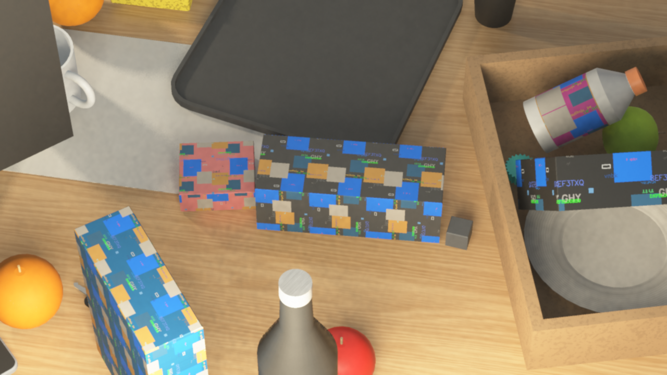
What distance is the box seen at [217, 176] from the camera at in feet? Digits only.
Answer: 6.4
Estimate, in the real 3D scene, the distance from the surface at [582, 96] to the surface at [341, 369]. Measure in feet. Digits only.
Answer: 1.4
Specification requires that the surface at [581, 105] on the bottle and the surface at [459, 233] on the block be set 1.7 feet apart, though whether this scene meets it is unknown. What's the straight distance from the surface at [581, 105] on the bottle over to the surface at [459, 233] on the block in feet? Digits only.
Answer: 0.6
